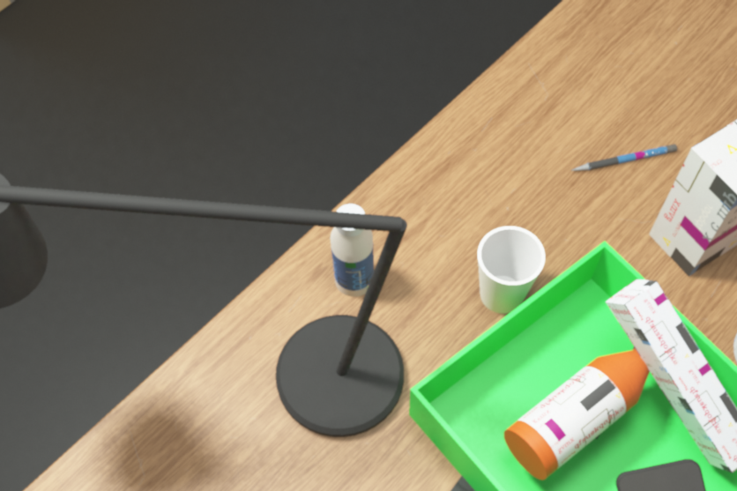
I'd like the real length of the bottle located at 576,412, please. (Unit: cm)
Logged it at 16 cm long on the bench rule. 16 centimeters.
